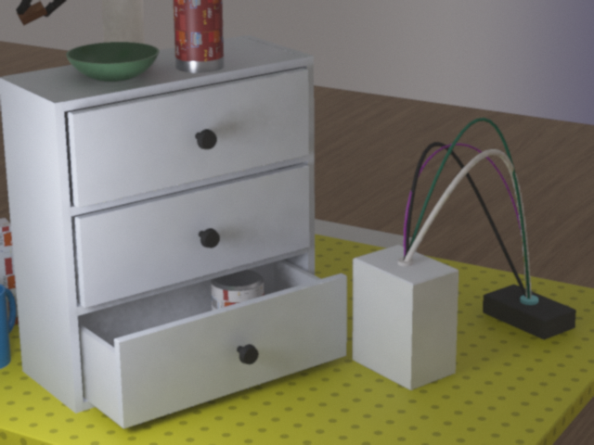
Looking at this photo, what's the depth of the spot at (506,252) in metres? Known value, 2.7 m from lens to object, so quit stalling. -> It's 2.7 m away.
